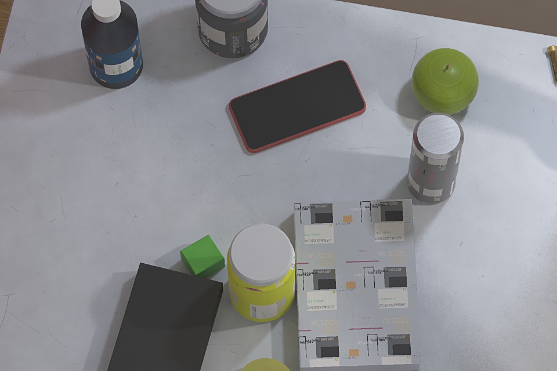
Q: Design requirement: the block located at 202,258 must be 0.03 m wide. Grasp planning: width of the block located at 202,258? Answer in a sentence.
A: The block located at 202,258 measures 0.04 m across.
